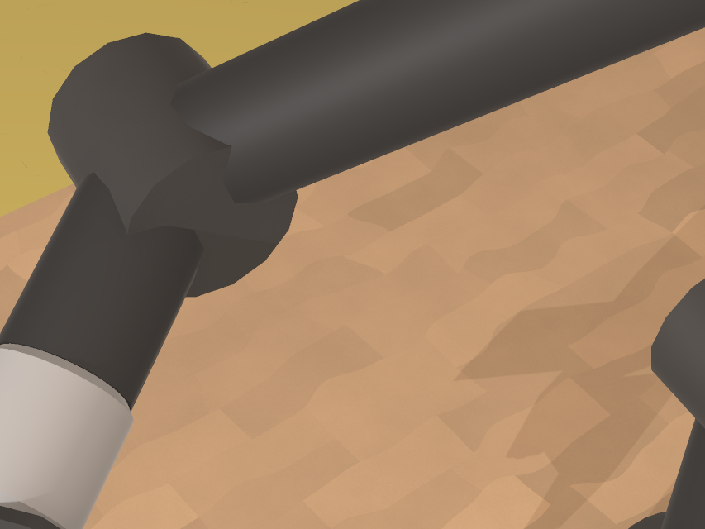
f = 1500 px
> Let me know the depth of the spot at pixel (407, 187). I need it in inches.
28 in, roughly.
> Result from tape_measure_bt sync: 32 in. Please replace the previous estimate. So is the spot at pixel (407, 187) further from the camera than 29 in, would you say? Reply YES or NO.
YES
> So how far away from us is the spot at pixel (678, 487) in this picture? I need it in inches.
Depth: 21.7 in.
